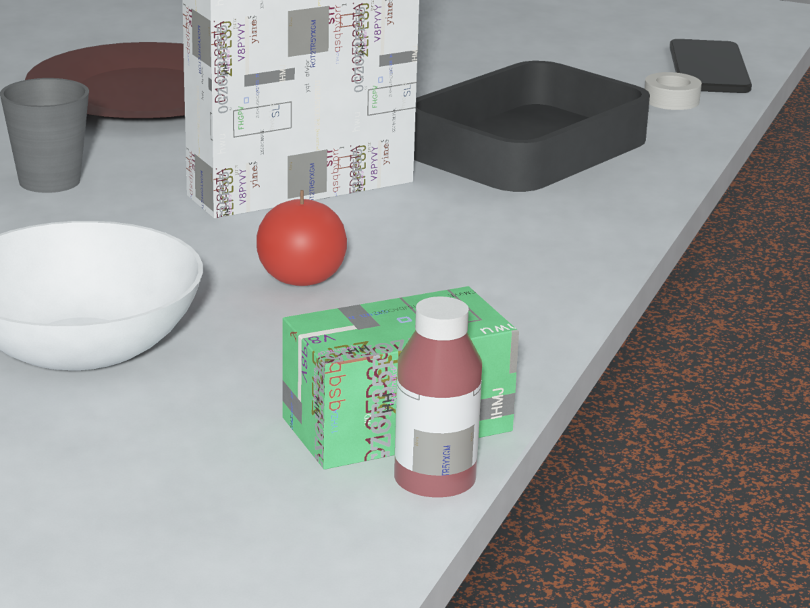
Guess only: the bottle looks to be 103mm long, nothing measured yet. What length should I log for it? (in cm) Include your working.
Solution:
Distance from the camera ≈ 105.4 cm
Endpoints: (434, 496), (442, 296)
Apparent size = √((442 - 434)² + (496 - 296)²) = 200 px
Focal length ≈ 1830 px
Physical size = distance from the camera · apparent size / focal length = 105.4 · 200 / 1830 = 11.5 cm
